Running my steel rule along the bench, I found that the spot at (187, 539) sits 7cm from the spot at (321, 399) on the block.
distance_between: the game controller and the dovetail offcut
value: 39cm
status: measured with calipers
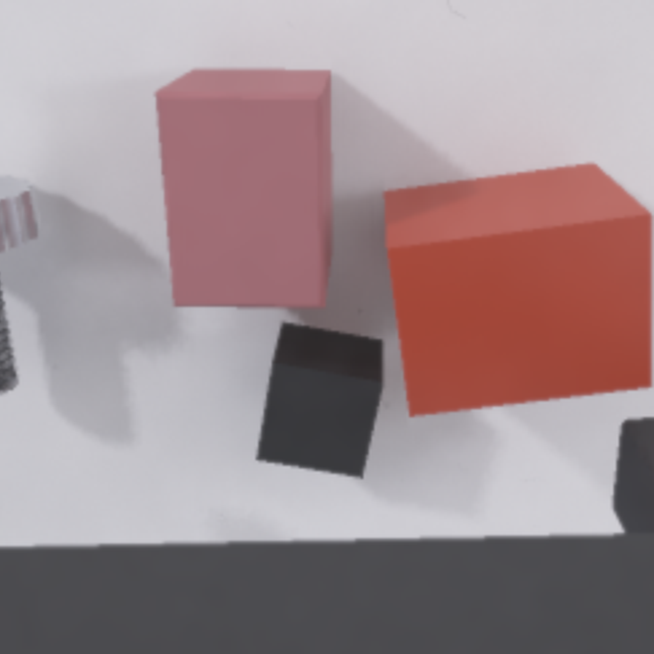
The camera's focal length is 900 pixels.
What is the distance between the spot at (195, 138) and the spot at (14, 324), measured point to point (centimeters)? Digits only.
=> 8.4
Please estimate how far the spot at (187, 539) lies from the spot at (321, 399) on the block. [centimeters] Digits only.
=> 7
